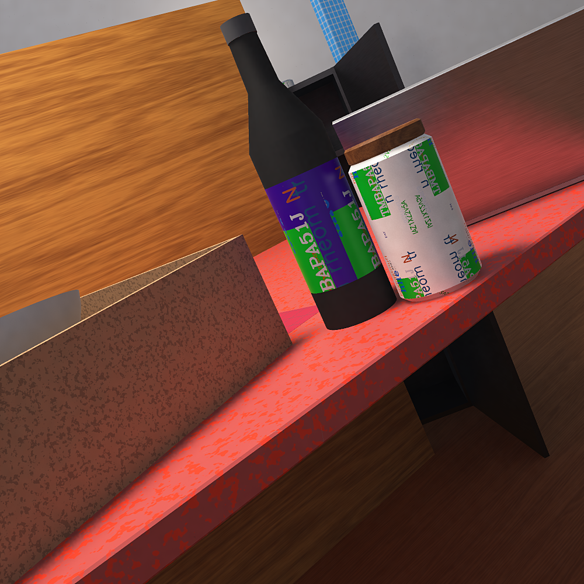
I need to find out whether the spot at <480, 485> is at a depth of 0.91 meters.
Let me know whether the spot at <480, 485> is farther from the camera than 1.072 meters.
Yes
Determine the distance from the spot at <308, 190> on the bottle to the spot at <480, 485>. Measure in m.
Approx. 1.242 meters
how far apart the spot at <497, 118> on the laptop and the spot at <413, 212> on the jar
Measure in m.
Approx. 0.261 meters
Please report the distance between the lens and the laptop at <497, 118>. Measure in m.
Approx. 0.754 meters
